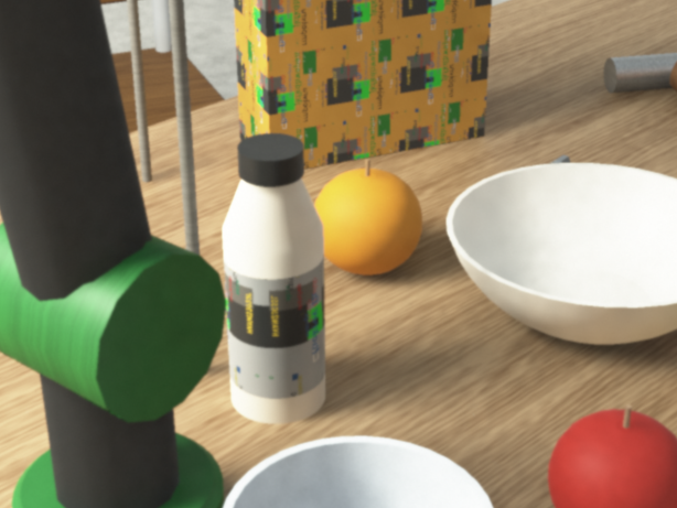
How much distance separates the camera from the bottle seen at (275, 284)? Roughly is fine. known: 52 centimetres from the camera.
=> 52 centimetres
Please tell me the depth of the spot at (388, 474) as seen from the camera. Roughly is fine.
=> Approx. 41 centimetres
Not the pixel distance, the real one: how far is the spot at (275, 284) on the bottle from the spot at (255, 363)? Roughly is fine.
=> Approx. 4 centimetres
